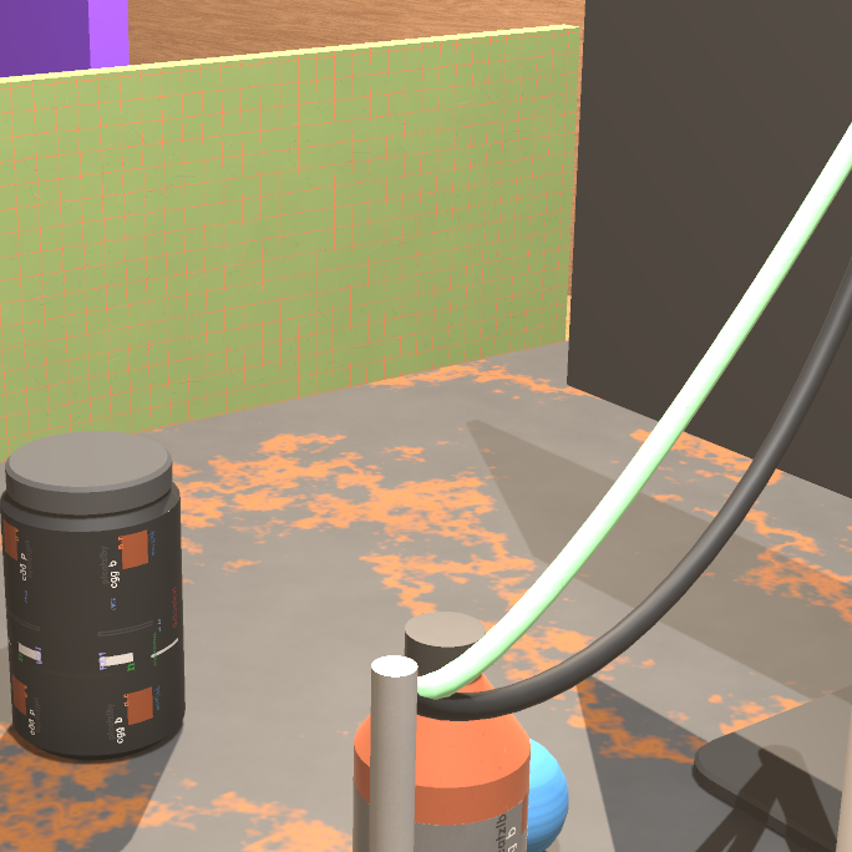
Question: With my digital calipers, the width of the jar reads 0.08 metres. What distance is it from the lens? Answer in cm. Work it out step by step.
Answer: True size ~ 8.0 cm (from the question)
Opposite edges: (5, 598), (182, 592)
Size in the image = sqrt((182 - 5)**2 + (598 - 592)**2) = 177 px
Focal length ~ 1900 px
Distance from the camera = focal length * true size / size in the image = 1900 * 8.0 / 177 = 85.9 cm
